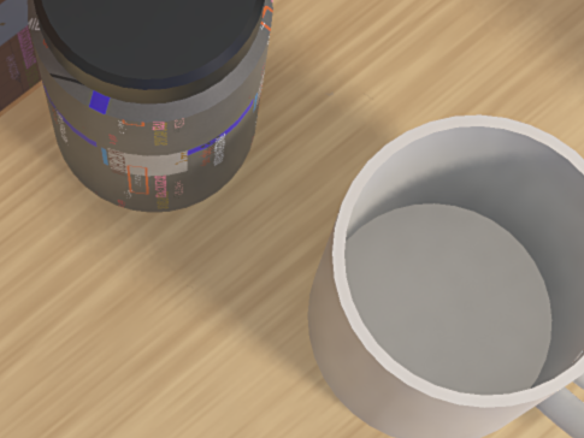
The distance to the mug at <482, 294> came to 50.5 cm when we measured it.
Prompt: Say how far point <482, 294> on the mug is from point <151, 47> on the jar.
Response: 15.4 cm.

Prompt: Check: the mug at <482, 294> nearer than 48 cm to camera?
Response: No.

